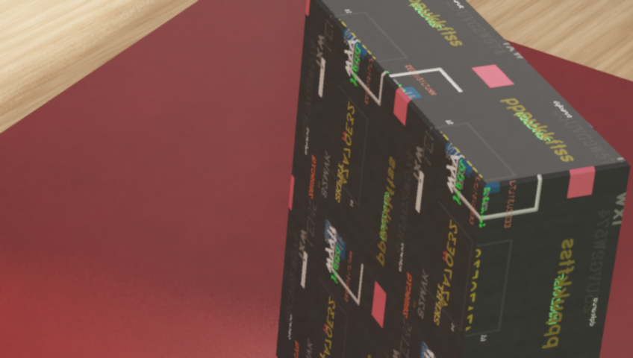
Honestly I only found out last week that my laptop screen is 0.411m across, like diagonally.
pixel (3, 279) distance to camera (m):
0.804
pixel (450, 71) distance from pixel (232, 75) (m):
0.342
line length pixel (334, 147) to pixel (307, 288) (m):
0.044
